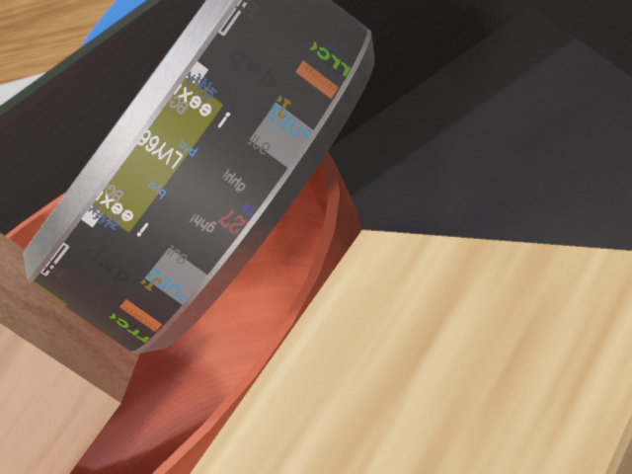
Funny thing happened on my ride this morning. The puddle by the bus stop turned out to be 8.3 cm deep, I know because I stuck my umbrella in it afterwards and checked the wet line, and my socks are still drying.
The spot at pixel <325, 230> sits 29.5 cm from the camera.
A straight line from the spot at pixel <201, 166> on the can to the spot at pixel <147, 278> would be 2.5 cm long.
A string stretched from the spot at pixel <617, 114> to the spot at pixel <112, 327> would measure 16.1 cm.
